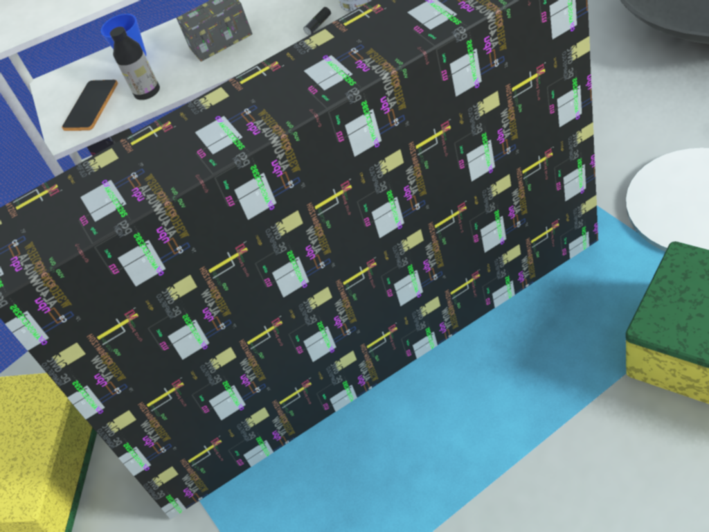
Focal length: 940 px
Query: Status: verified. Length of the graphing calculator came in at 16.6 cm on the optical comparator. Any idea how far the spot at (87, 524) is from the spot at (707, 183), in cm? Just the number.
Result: 41.2
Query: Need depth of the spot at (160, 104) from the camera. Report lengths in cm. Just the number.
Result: 189.4
